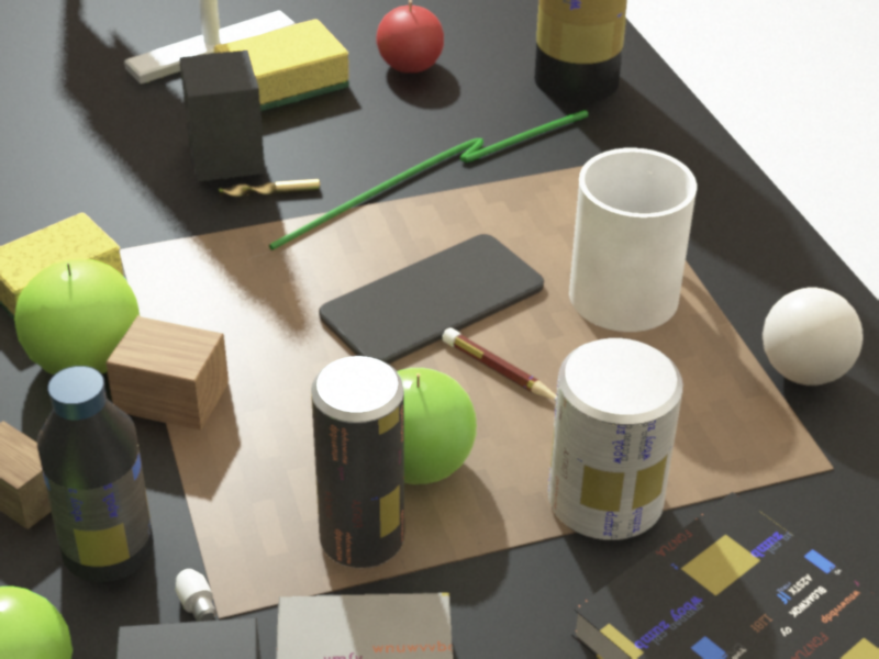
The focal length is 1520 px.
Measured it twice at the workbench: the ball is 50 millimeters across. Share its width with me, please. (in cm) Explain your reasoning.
True size ≈ 5.0 cm, as given
There's nothing to calculate: the width is 5.0 cm.
